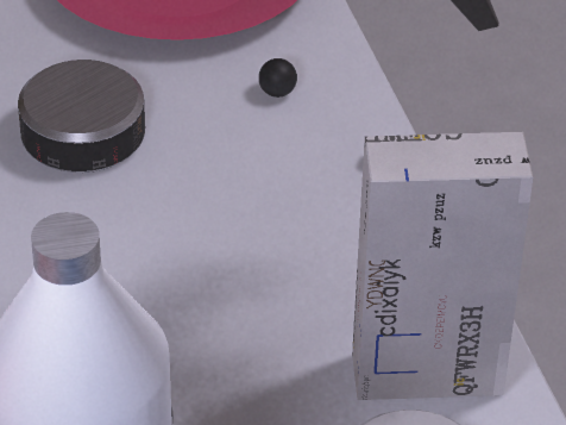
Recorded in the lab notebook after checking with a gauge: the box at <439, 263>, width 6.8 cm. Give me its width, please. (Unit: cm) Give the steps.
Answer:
Real size = 6.8 cm (from the question)
There's nothing to calculate: the width is 6.8 cm.
